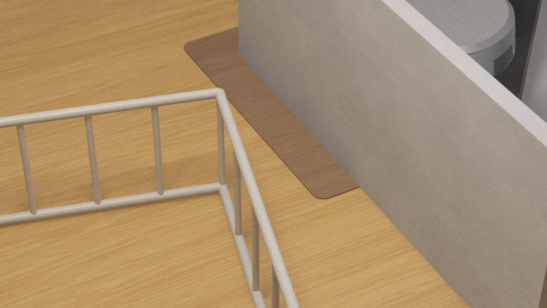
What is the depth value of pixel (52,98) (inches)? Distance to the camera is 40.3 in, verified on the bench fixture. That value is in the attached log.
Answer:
40.3
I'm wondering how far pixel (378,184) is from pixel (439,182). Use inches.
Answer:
3.5
